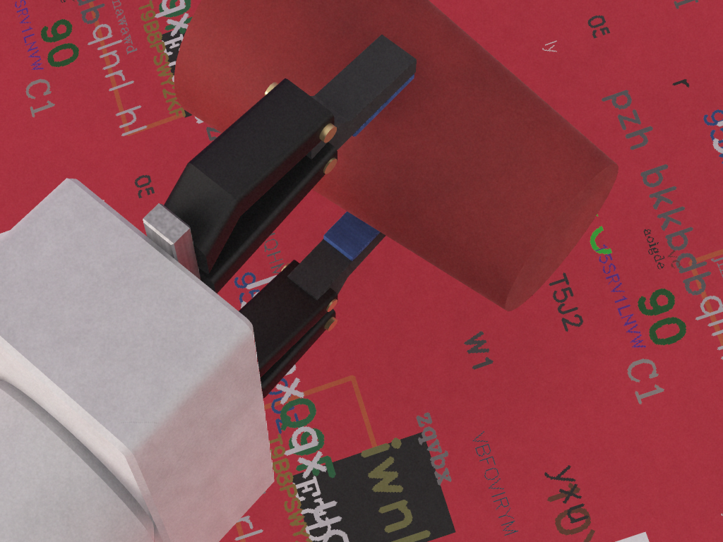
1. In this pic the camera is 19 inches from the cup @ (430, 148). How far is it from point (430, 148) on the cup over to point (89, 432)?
6.1 inches
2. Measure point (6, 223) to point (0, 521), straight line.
12 inches
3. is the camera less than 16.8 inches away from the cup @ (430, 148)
no
